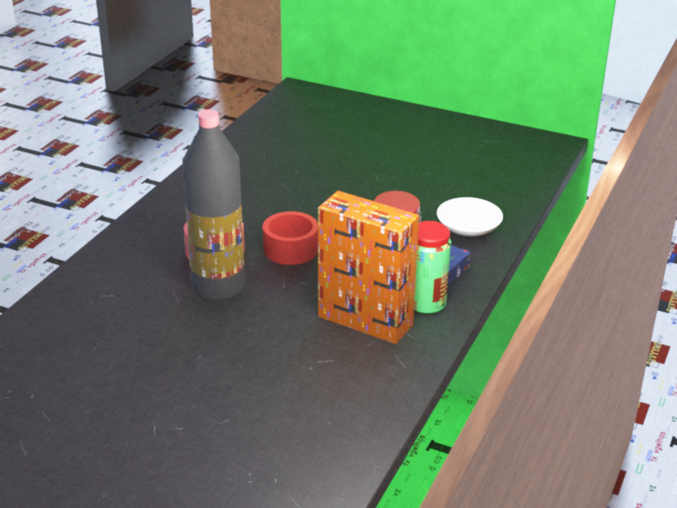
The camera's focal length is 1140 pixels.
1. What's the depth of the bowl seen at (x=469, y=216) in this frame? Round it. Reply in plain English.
Maybe 2.1 meters.
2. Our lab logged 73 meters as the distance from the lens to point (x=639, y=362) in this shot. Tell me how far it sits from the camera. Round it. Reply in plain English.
Roughly 2.4 meters. The 73 meters figure must have the wrong number or unit.
